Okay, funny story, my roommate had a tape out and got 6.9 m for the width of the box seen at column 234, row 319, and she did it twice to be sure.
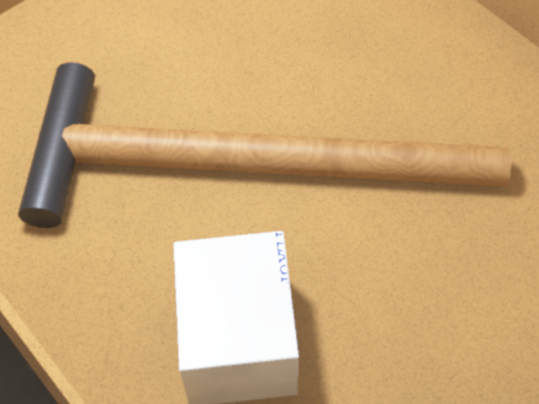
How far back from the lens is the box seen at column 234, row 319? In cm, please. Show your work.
6.9 m can't be right, so I'll go by the picture.
Real size ≈ 5.9 cm
Endpoints: (178, 325), (292, 312)
Apparent size = sqrt((292 - 178)^2 + (325 - 312)^2) = 115 px
Focal length ≈ 950 px
Depth = focal length * real size / apparent size = 950 * 5.9 / 115 = 48.7 cm
